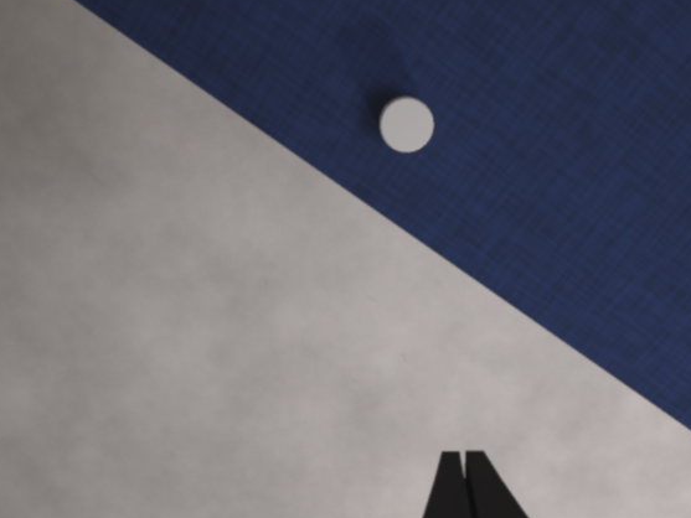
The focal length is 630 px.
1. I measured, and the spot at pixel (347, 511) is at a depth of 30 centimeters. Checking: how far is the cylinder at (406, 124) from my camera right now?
23.2 centimeters
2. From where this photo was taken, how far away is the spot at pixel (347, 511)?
30 centimeters
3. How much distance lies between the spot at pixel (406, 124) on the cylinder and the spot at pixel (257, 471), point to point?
17.4 centimeters
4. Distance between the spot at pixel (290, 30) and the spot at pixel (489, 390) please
17.4 centimeters
